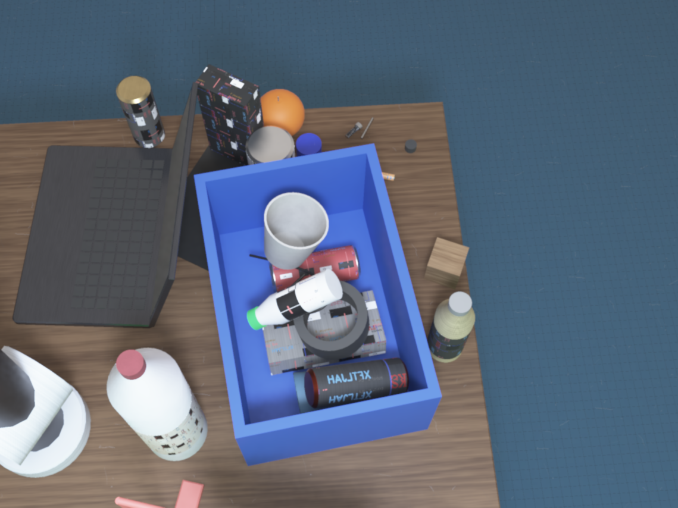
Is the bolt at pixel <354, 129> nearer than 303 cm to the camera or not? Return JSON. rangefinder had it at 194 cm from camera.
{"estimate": true}
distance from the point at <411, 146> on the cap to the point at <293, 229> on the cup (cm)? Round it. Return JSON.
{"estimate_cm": 39}
